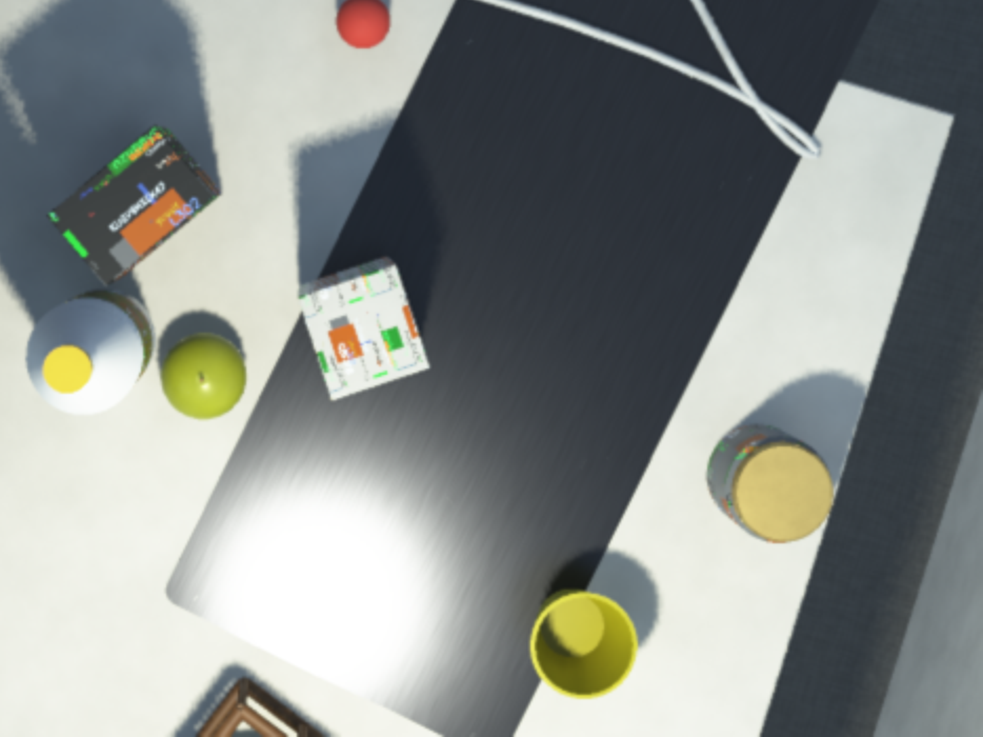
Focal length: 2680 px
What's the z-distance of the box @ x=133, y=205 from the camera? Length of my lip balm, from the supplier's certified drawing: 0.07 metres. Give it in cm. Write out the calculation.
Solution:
Actual size: about 9.8 cm
Edges: (77, 252), (190, 157)
Size in the image = sqrt((190 - 77)^2 + (252 - 157)^2) = 148 px
Distance = focal length * actual size / size in the image = 2680 * 9.8 / 148 = 177.5 cm
